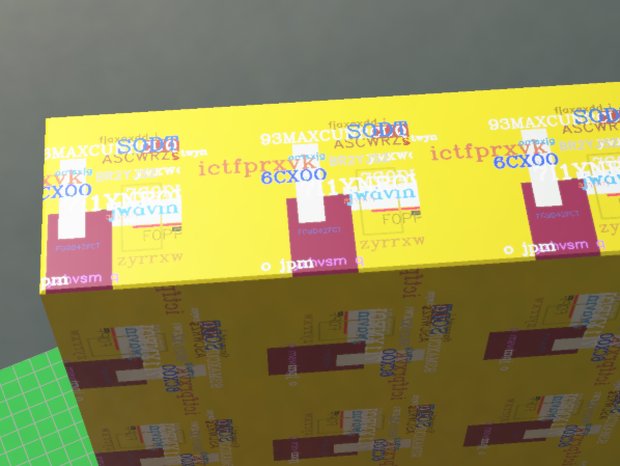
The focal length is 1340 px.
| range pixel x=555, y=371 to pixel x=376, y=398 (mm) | 54 |
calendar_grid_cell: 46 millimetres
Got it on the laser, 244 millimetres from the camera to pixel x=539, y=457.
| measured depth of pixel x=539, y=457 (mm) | 244 |
